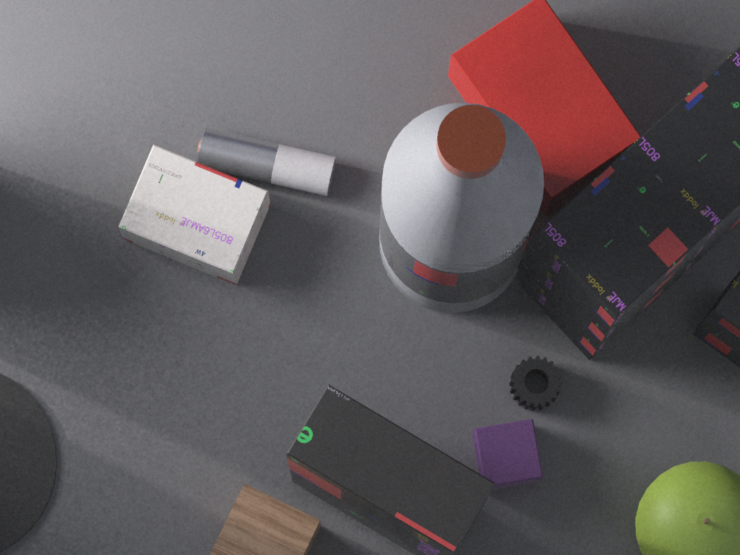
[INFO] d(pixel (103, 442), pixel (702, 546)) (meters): 0.3
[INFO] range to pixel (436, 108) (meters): 1.6
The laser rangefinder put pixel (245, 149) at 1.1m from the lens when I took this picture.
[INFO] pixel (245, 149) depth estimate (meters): 1.1
